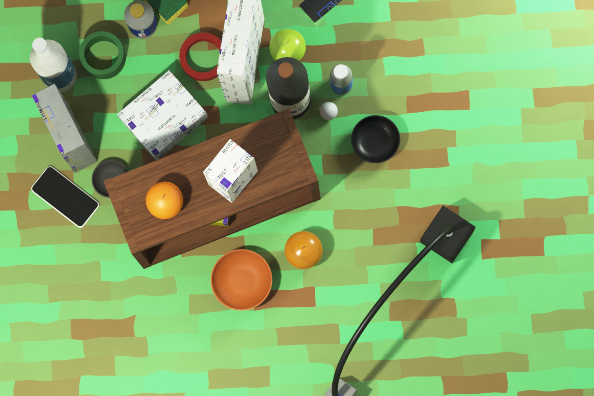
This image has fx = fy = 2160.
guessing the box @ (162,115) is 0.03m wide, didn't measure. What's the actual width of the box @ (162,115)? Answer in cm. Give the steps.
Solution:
Depth ≈ 469.8 cm
Edges: (136, 137), (189, 93)
Size in the image = sqrt((189 - 136)^2 + (137 - 93)^2) = 69 px
True size = depth * size in the image / focal length = 469.8 * 69 / 2160 = 15.0 cm
